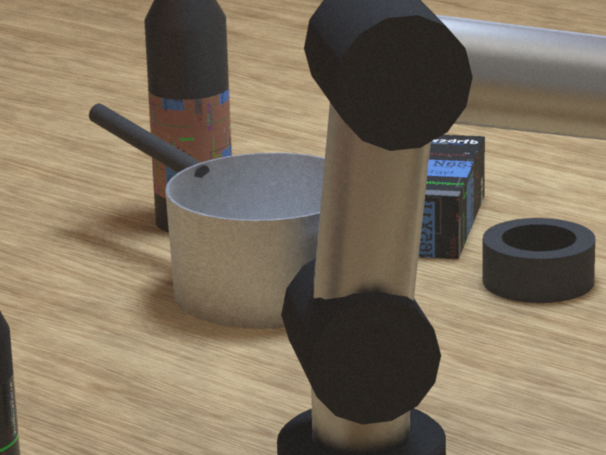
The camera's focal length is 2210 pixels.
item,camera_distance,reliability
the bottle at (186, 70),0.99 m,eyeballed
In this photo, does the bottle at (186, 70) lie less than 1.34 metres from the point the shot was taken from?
No

